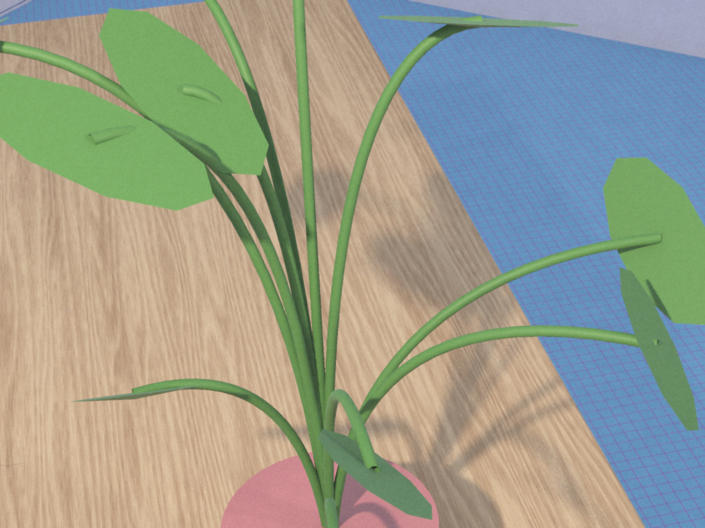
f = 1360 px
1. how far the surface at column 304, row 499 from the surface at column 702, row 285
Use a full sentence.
The 3D distance between the surface at column 304, row 499 and the surface at column 702, row 285 comes to 194 millimeters.
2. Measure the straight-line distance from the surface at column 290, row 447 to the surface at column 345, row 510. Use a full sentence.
The segment joining the surface at column 290, row 447 and the surface at column 345, row 510 has a length of 161 millimeters.
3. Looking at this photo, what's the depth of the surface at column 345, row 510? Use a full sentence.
In camera coordinates, the surface at column 345, row 510 has a depth of 570 millimeters.
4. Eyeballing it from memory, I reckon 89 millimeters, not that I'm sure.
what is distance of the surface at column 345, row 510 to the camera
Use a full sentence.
The camera is separated from the surface at column 345, row 510 by 570 millimeters.
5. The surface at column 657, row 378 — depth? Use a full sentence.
The surface at column 657, row 378 sits 424 millimeters from the camera.
